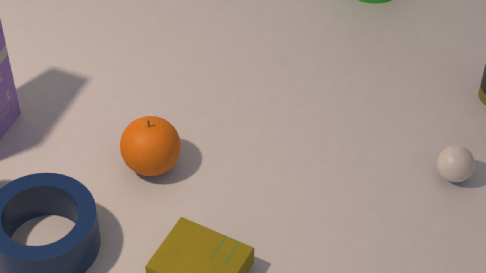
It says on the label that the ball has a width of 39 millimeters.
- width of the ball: 39 millimeters
